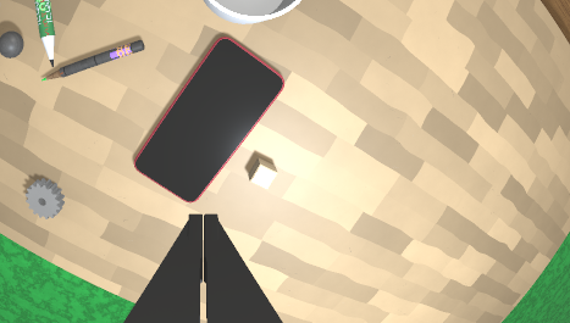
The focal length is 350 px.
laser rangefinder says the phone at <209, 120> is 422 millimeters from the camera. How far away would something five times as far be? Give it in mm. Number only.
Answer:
2110
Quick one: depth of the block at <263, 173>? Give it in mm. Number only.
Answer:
444
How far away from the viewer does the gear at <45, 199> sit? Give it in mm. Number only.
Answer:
405
